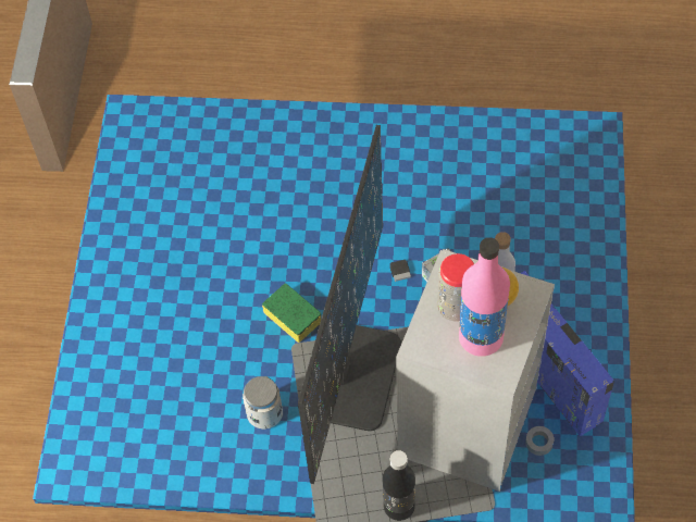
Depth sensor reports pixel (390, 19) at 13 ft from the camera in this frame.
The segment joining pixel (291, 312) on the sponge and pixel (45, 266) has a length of 4 ft.
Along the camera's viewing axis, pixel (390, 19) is 13 ft out.
